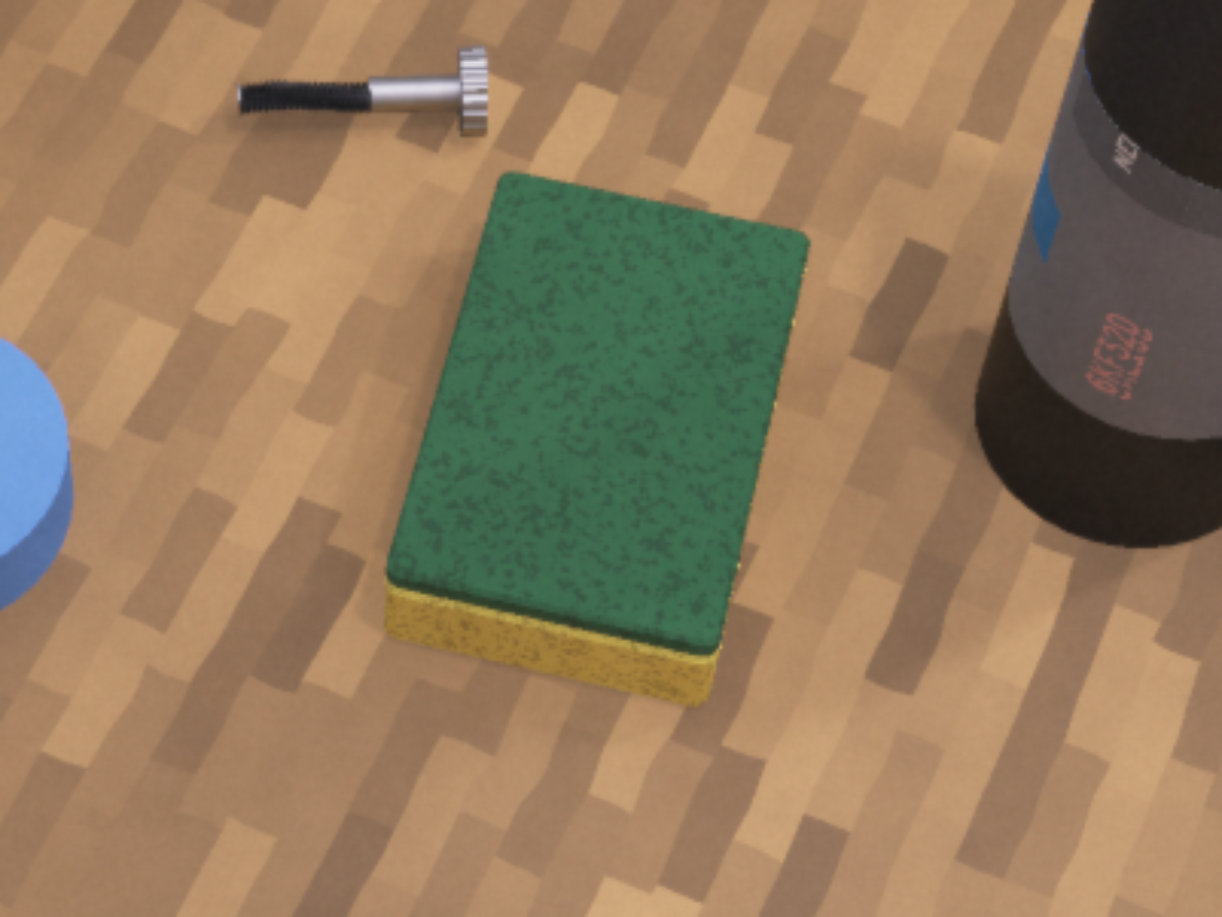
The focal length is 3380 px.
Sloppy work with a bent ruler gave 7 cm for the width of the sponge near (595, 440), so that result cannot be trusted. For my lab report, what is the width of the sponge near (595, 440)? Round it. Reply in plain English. My estimate is 6 cm.
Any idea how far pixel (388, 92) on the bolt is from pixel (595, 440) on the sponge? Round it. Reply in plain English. I get 10 cm.
